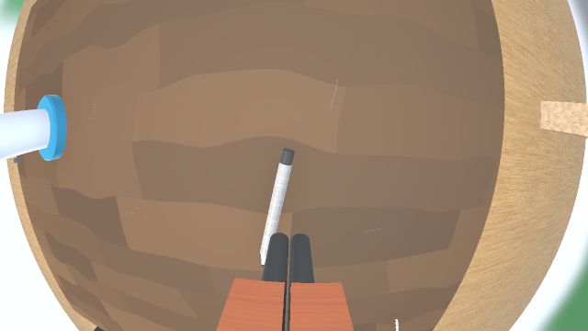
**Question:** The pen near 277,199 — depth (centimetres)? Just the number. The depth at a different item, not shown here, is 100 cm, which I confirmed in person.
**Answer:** 16.2

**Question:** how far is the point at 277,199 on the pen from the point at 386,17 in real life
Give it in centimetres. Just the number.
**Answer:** 17.9

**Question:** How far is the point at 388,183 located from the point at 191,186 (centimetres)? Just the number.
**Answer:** 16.9

